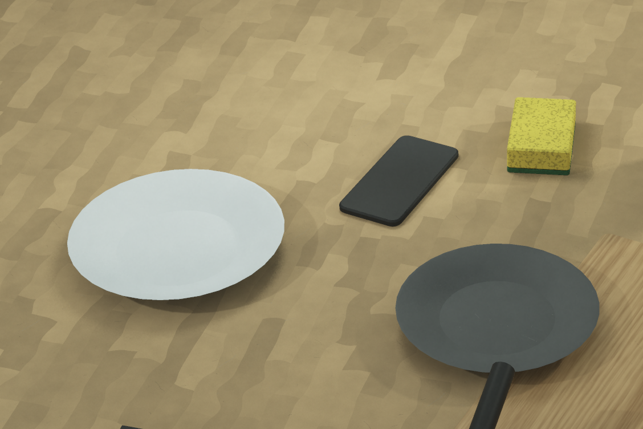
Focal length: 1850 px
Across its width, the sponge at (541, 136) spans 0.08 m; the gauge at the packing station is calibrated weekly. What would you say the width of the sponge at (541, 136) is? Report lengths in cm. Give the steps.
Real size = 8.0 cm, as given
There's nothing to calculate: the width is 8.0 cm.
